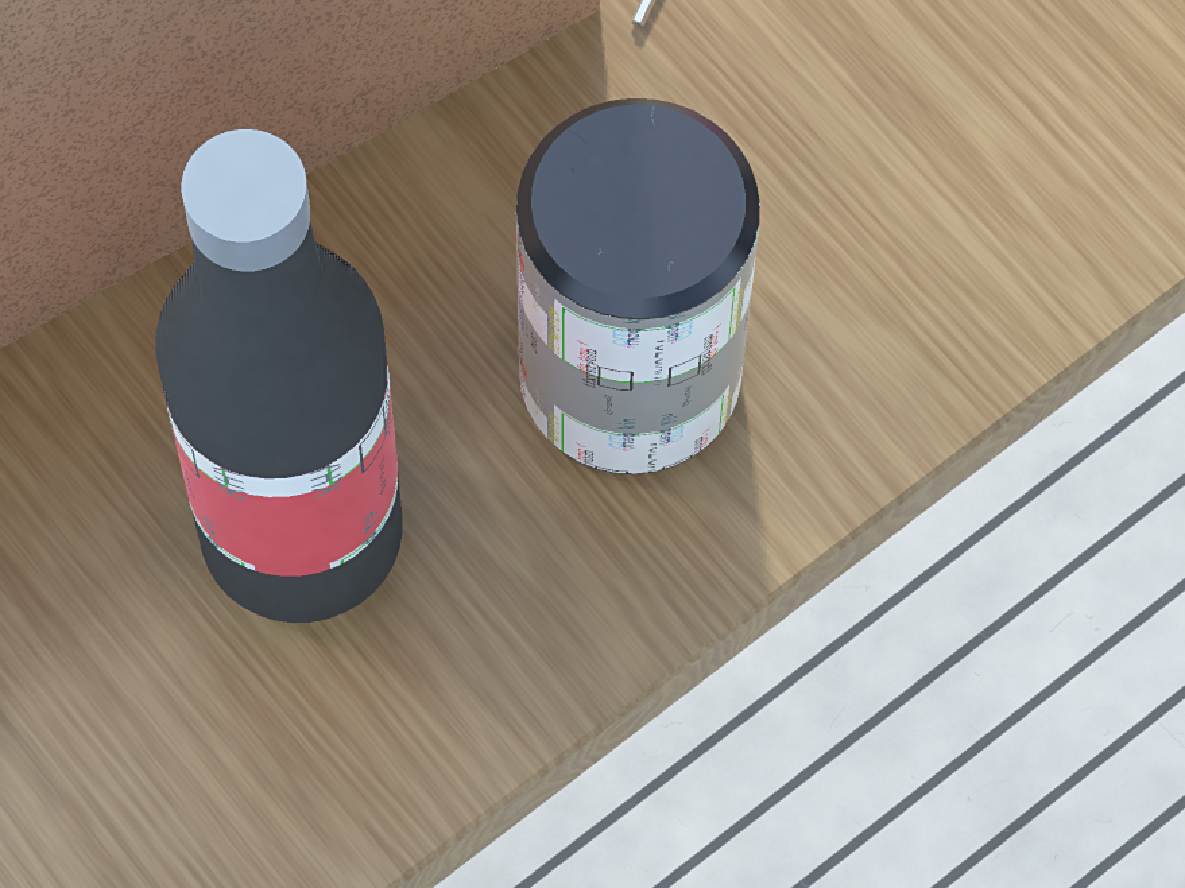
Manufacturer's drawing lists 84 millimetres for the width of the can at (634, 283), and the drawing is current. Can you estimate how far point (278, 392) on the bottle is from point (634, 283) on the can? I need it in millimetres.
142 millimetres
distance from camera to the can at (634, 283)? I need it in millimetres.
1363 millimetres
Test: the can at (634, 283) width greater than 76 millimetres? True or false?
true
